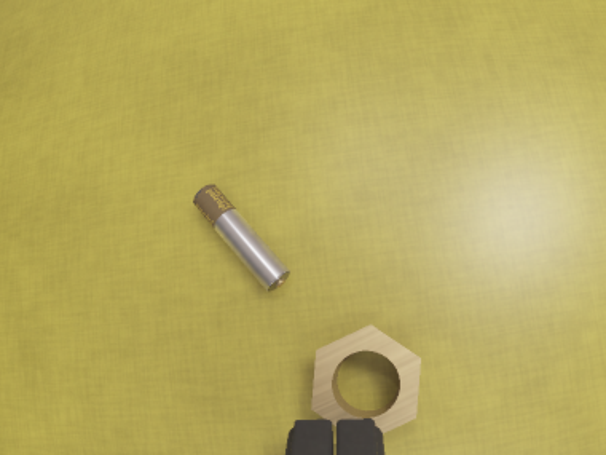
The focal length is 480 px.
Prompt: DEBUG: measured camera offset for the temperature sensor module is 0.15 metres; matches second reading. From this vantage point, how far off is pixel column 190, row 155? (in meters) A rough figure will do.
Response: The camera is separated from pixel column 190, row 155 by 0.19 metres.

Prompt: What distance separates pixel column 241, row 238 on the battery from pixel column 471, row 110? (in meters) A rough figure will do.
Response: Between pixel column 241, row 238 on the battery and pixel column 471, row 110, the distance is 0.1 metres.

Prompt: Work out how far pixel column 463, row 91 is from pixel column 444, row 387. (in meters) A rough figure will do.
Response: The straight-line distance between pixel column 463, row 91 and pixel column 444, row 387 is 0.11 metres.

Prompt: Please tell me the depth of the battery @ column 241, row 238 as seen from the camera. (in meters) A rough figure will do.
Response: The range from the camera to the battery @ column 241, row 238 is 0.16 metres.

